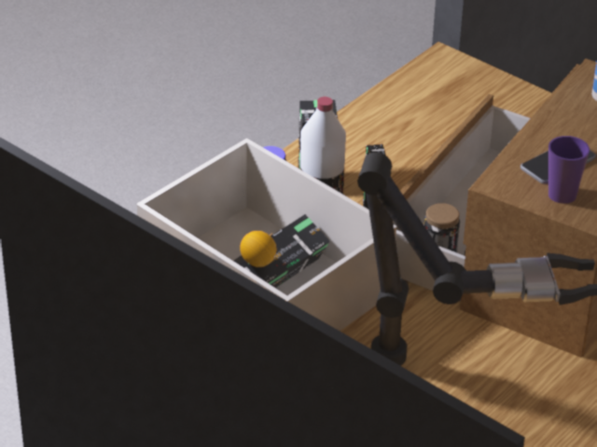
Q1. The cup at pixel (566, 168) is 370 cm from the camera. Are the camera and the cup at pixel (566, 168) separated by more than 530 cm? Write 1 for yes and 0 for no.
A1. 0

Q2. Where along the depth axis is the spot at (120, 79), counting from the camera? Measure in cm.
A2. ~601 cm.

